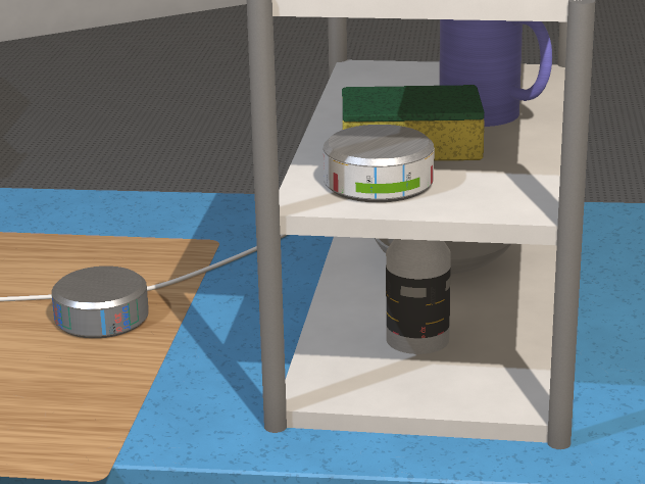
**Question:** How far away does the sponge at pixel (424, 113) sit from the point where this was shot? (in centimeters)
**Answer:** 118.3

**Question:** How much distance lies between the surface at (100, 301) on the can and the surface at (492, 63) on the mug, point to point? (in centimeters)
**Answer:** 39.7

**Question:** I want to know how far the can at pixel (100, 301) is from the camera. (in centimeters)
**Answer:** 130.9

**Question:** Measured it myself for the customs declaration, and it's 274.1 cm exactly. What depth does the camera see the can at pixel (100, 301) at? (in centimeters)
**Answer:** 274.1

